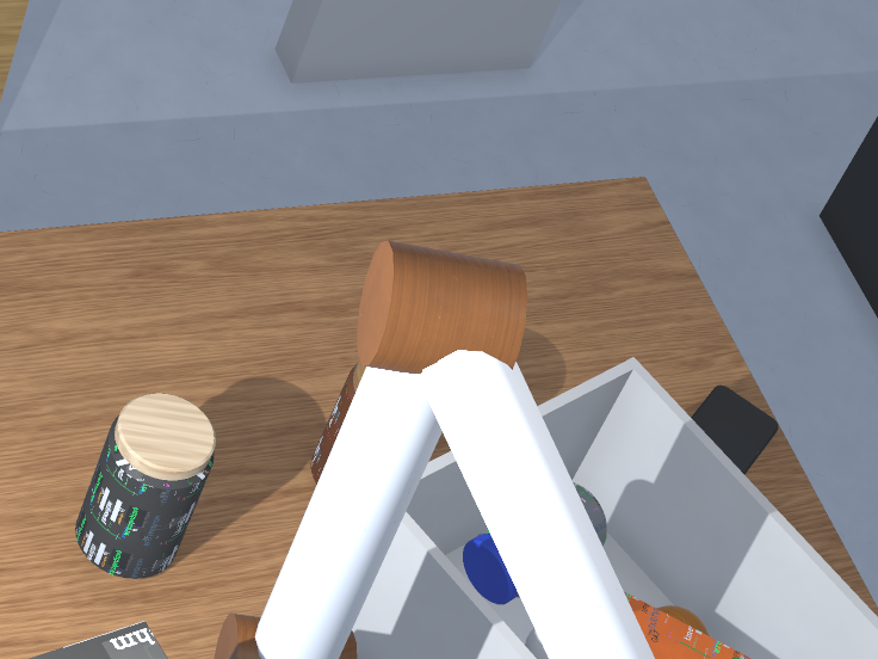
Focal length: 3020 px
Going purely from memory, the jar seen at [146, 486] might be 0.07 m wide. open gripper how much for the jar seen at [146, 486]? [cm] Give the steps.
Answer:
Depth ≈ 236.7 cm
Edge pixels: (95, 467), (196, 504)
Size in pixels = sqrt((196 - 95)^2 + (504 - 467)^2) = 108 px
True size = depth * size in pixels / focal length = 236.7 * 108 / 3020 = 8.5 cm
